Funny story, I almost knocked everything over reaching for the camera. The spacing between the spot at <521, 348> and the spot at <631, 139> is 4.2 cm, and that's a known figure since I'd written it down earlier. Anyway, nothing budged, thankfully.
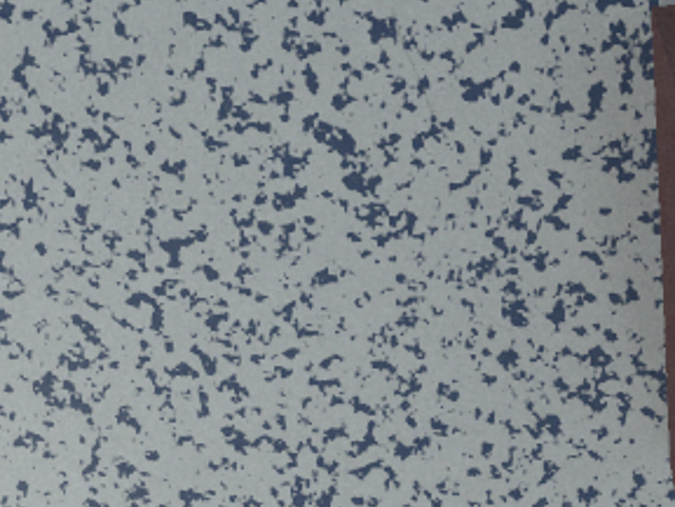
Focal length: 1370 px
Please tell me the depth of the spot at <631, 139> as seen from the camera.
21.9 cm
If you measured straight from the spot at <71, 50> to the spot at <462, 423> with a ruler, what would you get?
9.2 cm
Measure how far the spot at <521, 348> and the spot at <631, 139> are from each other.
4.2 cm
